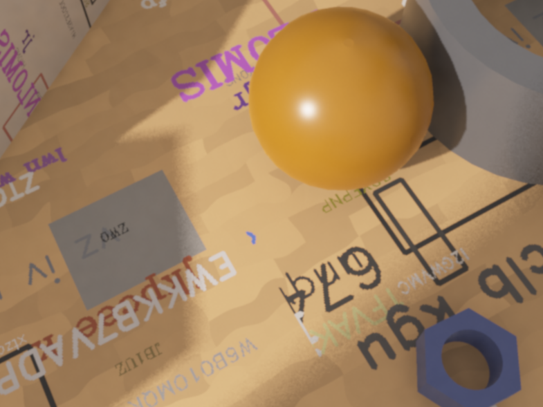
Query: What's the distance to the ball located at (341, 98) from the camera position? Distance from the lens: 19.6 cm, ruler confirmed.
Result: 19.6 cm
